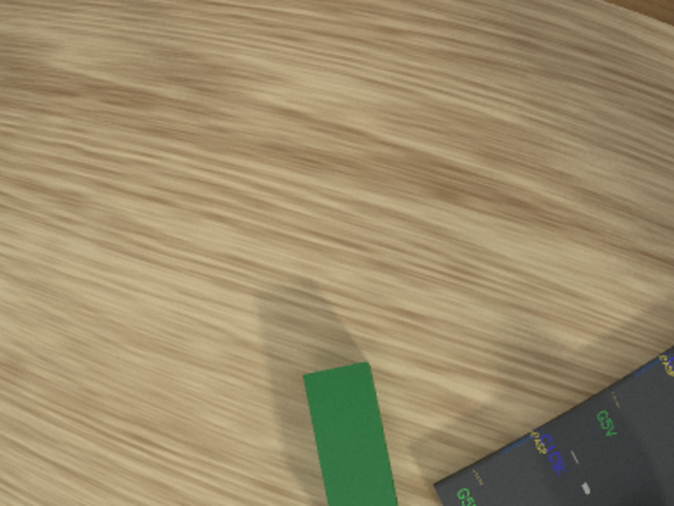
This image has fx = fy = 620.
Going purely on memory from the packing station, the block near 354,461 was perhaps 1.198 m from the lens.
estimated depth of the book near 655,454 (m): 0.222
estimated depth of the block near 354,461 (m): 0.225
